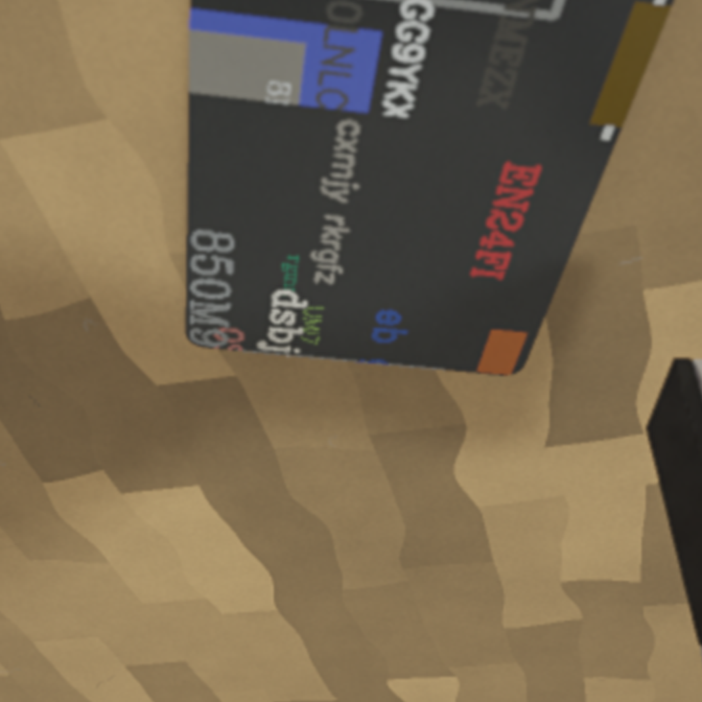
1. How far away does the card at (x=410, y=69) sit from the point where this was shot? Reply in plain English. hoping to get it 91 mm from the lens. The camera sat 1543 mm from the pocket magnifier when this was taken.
Approximately 120 mm.
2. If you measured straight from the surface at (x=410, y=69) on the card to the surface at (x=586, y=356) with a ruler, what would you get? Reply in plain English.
~63 mm
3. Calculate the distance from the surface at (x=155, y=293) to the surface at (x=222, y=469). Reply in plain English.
Straight line: 48 mm.
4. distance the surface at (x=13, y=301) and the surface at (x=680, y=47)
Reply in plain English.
Around 101 mm, point to point.
